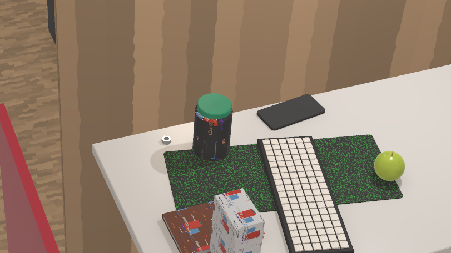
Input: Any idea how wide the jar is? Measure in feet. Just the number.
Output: 0.3
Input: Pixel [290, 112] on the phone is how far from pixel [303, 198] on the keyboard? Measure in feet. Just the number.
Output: 1
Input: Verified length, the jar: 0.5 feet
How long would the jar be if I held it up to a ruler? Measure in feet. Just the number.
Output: 0.5
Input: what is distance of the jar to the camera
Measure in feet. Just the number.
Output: 6.4
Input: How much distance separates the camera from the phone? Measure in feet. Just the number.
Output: 7.1
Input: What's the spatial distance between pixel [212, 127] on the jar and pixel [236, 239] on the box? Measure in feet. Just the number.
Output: 1.2
